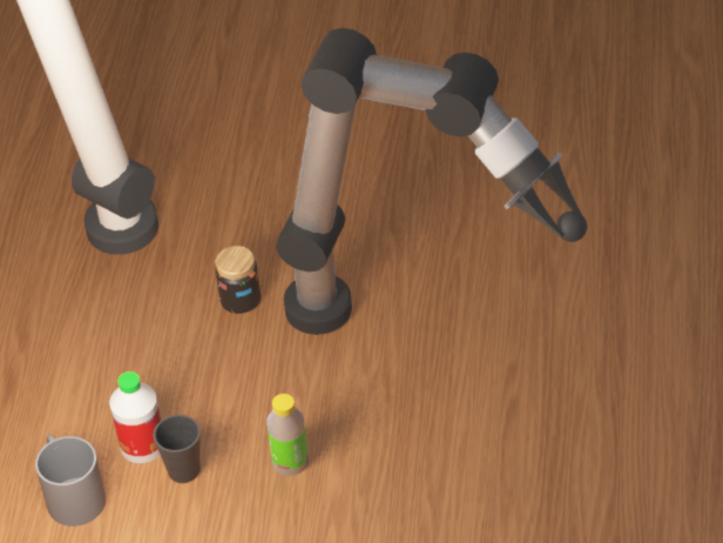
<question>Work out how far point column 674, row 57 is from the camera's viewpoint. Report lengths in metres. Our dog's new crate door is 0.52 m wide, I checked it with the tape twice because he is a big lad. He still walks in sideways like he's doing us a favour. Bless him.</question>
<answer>3.4 m</answer>
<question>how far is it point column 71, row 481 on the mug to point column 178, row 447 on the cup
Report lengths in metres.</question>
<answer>0.16 m</answer>
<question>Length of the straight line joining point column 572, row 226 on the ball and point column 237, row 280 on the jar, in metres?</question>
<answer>0.56 m</answer>
